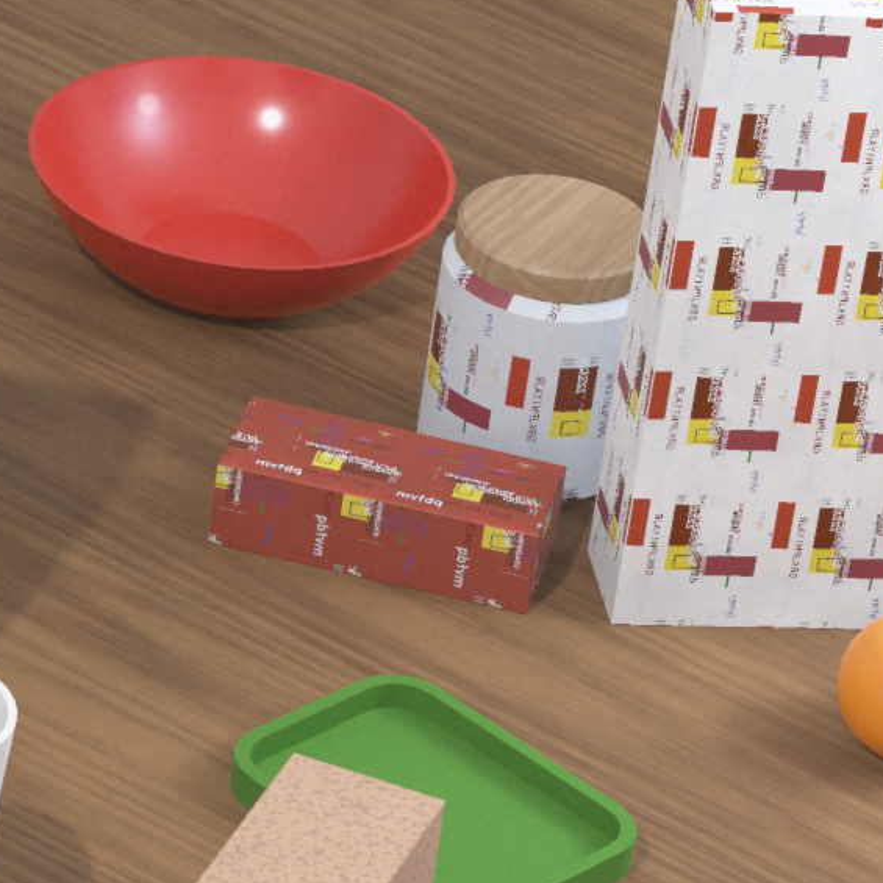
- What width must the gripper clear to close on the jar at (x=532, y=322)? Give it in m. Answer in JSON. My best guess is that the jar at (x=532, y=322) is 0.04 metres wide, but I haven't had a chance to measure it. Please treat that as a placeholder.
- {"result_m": 0.08}
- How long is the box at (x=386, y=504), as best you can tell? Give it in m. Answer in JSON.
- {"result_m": 0.14}
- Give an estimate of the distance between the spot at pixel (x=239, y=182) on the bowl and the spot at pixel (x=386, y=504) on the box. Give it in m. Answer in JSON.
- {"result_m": 0.3}
